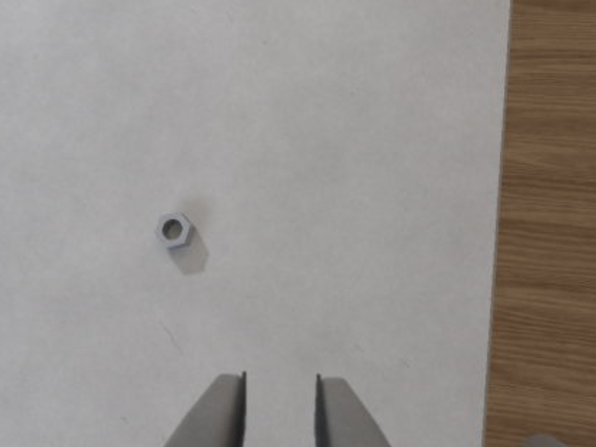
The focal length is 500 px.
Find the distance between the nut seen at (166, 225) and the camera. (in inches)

11.5 inches

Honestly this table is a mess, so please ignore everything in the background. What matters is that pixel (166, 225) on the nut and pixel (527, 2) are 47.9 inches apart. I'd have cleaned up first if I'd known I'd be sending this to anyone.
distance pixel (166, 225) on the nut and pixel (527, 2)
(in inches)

47.9 inches

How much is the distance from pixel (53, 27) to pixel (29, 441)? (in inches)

10.4 inches

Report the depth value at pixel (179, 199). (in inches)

11.8 inches

